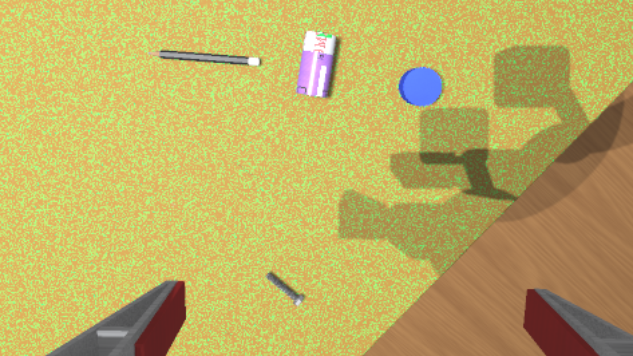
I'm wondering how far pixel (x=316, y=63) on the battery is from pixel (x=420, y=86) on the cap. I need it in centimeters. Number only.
8.7

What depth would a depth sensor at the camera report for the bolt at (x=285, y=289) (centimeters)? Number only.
42.8

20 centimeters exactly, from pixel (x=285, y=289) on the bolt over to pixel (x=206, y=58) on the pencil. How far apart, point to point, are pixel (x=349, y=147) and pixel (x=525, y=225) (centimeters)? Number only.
91.7

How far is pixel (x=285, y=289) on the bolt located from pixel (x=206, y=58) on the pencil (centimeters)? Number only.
20

